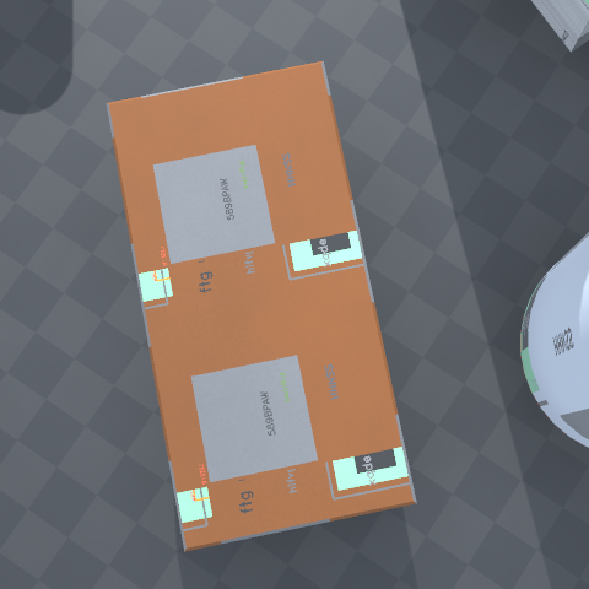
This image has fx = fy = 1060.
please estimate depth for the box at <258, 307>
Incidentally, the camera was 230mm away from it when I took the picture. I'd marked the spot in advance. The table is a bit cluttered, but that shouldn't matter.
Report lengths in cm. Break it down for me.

Depth = 23.0 cm (your figure)
There's nothing to calculate: the depth is 23.0 cm.
